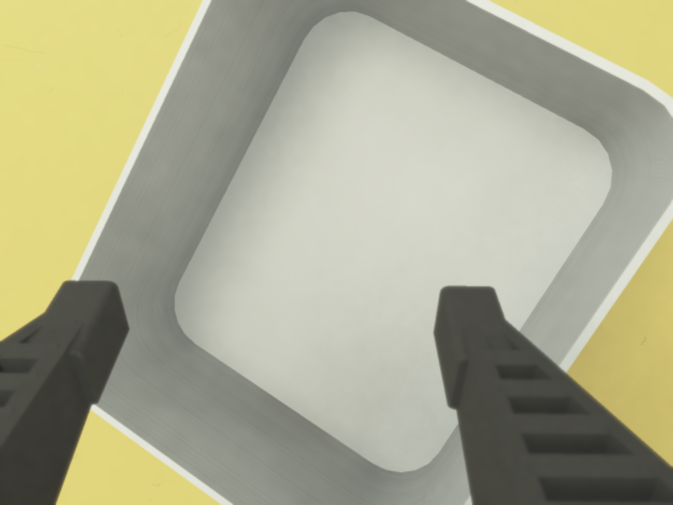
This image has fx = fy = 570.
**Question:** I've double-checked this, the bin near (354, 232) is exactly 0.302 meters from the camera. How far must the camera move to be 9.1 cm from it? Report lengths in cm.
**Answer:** 21.1 cm

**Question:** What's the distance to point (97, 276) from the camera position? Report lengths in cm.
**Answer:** 24.4 cm

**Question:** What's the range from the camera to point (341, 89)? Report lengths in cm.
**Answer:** 29.7 cm

